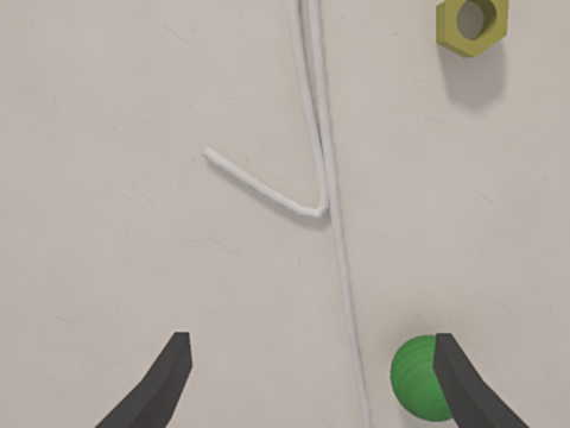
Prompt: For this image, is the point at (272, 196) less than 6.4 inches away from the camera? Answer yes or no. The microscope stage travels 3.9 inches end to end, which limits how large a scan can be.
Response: No

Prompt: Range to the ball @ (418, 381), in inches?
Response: Estimated at 9.8 inches.

